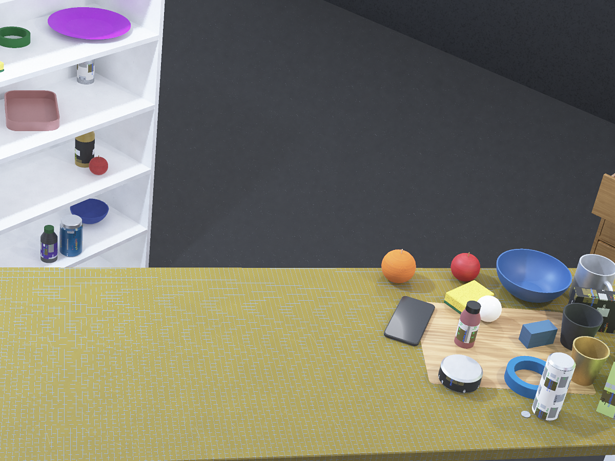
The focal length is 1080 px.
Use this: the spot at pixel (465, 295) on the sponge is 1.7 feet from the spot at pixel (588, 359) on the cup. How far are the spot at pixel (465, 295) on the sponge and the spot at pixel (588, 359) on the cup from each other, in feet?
1.7 feet

